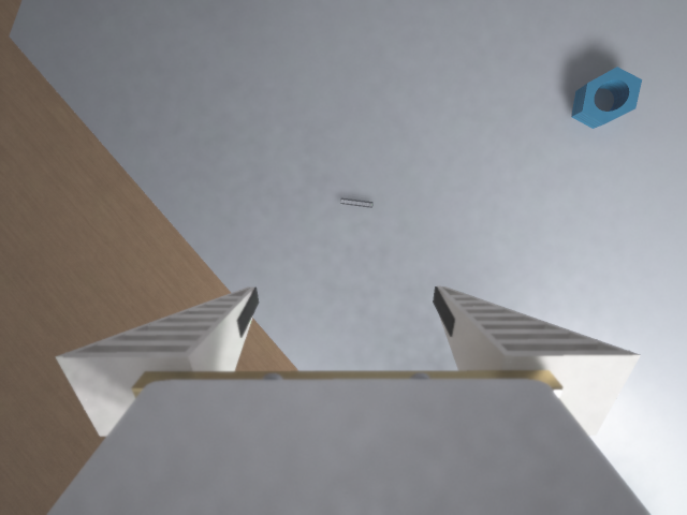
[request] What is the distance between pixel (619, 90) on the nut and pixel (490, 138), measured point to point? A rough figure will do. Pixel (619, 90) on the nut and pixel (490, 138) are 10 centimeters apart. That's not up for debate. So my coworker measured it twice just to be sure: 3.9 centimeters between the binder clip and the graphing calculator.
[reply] 10 centimeters
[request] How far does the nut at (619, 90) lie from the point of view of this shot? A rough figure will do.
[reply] 24 centimeters
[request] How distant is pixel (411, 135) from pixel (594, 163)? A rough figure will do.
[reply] 17 centimeters
